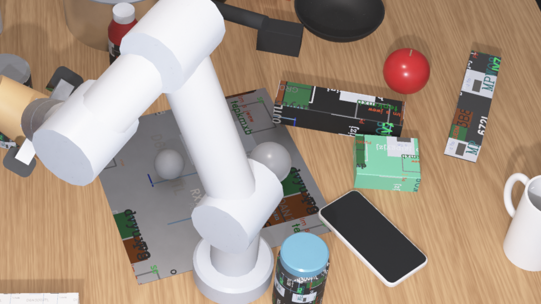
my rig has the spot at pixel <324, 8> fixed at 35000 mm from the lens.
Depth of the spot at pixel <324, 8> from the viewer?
35000 mm can't be right. It looks like about 1649 mm.

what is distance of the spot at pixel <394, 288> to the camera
1319 mm

